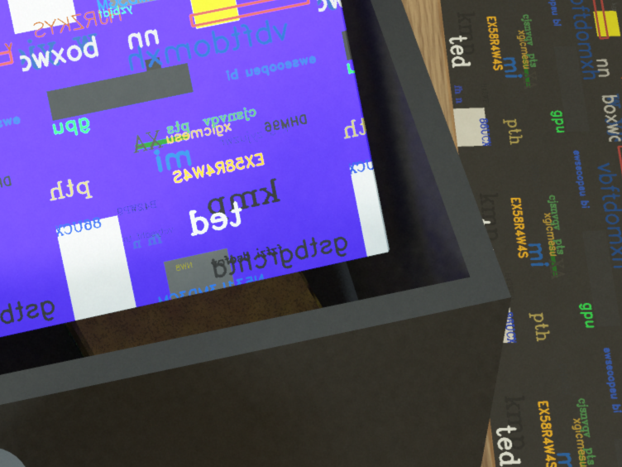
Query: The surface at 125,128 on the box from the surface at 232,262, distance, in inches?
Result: 2.9 inches
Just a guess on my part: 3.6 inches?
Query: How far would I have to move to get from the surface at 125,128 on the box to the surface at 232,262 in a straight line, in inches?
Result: 2.9 inches
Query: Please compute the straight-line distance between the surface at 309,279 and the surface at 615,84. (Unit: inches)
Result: 52.5 inches
